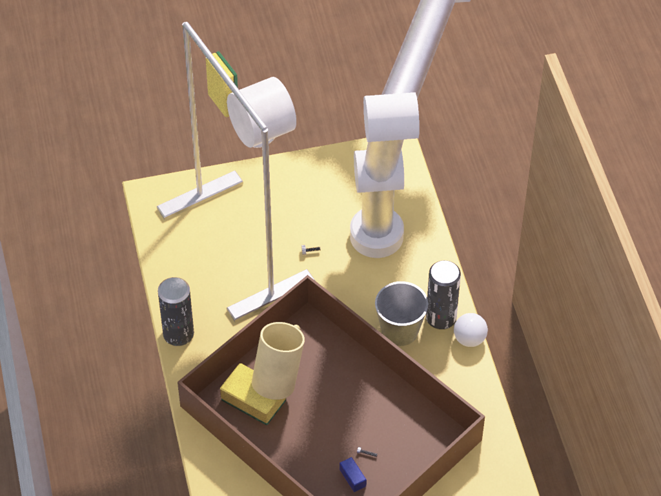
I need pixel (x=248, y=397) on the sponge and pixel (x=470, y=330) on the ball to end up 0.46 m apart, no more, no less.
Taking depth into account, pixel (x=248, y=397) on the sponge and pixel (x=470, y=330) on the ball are 0.39 m apart.
